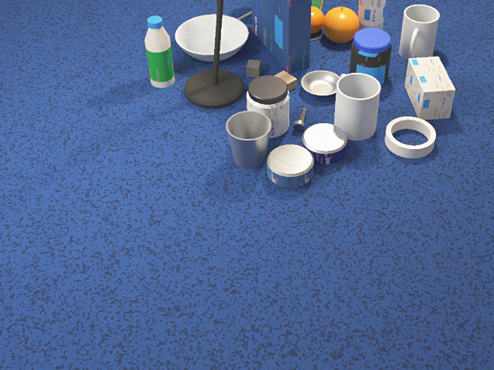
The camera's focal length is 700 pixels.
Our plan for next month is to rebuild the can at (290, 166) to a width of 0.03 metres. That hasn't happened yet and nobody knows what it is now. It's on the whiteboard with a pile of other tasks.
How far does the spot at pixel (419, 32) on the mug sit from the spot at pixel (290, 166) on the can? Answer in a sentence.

Taking depth into account, the spot at pixel (290, 166) on the can and the spot at pixel (419, 32) on the mug are 0.47 metres apart.

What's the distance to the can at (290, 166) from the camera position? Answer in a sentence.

In camera coordinates, the can at (290, 166) has a depth of 1.26 metres.

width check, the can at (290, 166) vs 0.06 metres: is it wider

Yes

